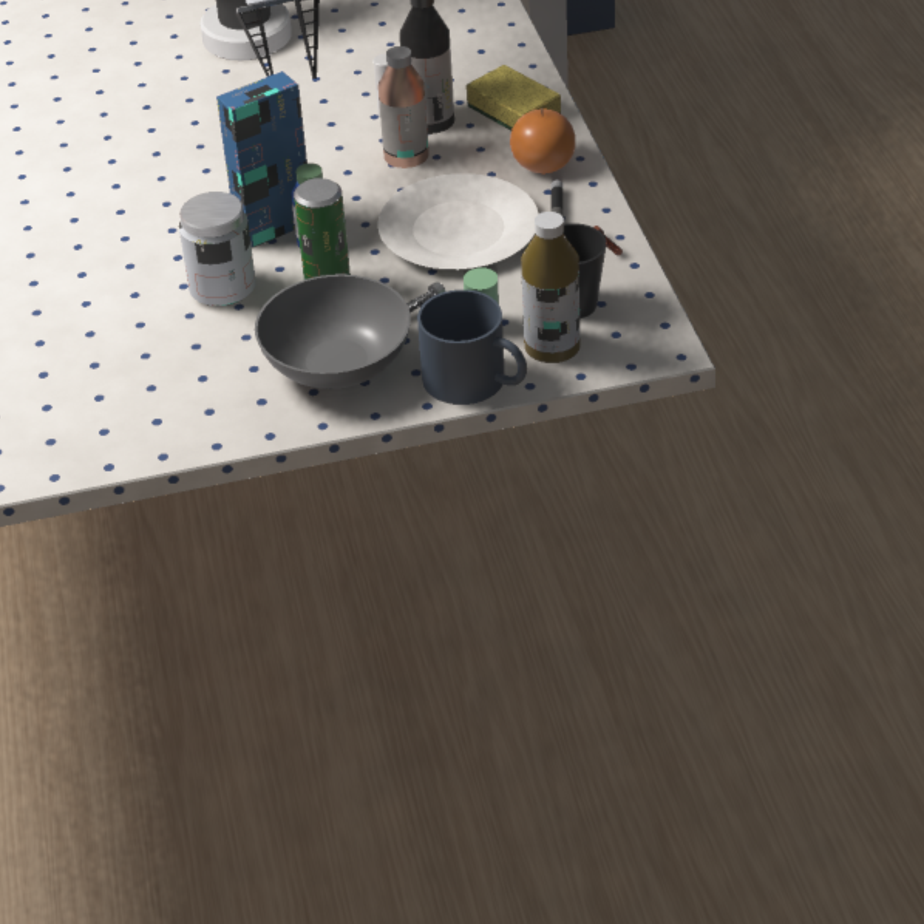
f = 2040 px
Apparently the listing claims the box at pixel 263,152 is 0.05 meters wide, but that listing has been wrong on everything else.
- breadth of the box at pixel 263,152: 0.09 meters.
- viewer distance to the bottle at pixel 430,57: 2.5 meters.
